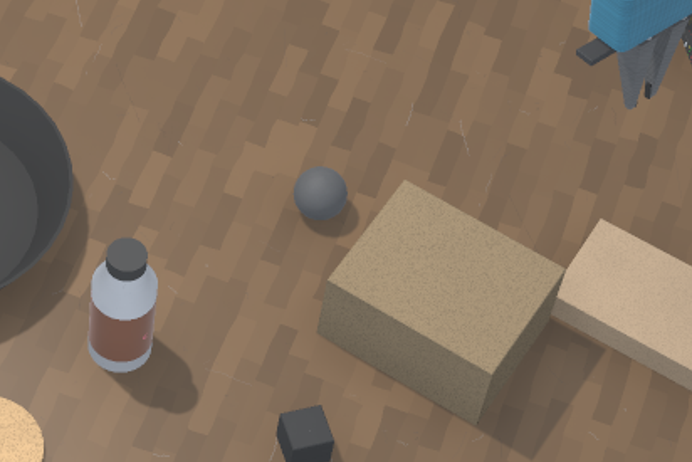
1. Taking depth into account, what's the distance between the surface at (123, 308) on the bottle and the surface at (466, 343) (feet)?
0.8ft
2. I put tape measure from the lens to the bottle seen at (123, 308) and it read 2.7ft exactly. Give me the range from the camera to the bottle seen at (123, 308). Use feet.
2.7ft
